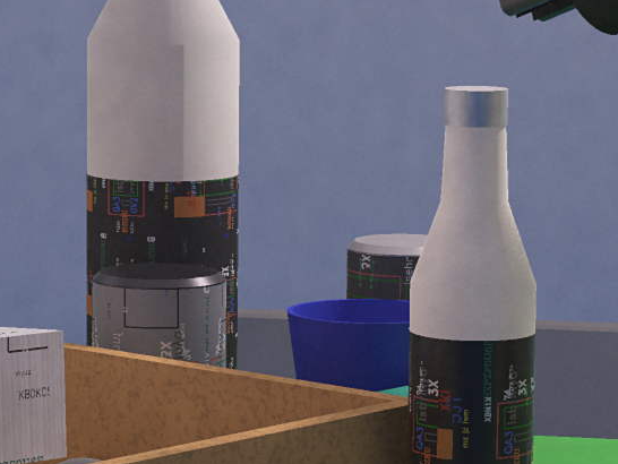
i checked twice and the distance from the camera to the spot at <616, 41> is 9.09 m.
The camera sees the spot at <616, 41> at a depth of 9.09 m.
